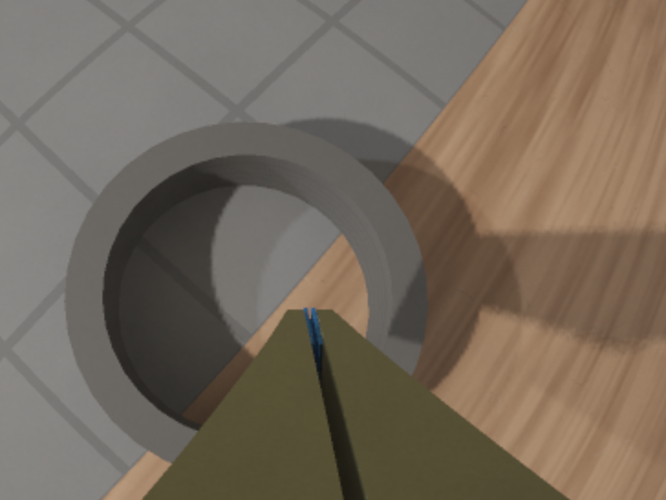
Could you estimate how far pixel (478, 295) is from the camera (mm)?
~178 mm.

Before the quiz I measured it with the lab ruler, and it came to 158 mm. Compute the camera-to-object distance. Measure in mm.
158 mm.

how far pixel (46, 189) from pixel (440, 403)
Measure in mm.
~125 mm.

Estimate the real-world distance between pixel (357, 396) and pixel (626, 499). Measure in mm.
~145 mm.

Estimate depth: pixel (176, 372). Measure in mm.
~135 mm.

